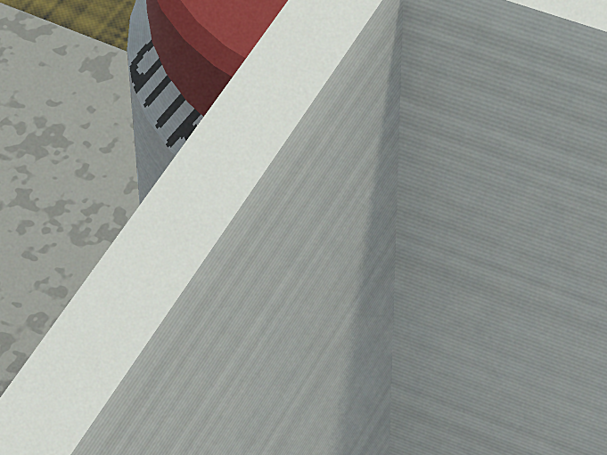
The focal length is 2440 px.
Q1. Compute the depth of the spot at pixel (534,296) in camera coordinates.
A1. Looks like 24.7 cm.

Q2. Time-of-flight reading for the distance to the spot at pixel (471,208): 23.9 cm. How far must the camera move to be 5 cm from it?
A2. That comes to 18.9 cm.

